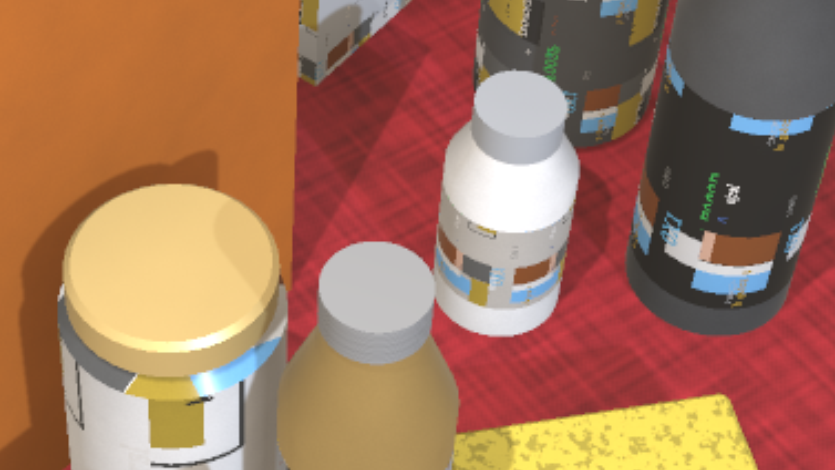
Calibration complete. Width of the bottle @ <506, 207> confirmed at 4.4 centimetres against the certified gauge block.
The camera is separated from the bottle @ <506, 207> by 68.4 centimetres.
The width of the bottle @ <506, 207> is 4.4 centimetres.
